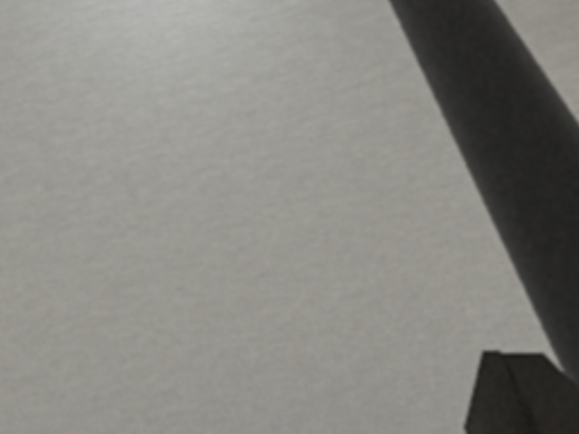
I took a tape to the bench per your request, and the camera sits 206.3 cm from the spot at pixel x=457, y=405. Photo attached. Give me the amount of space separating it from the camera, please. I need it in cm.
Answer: 206.3
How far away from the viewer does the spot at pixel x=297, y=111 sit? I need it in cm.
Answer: 158.1
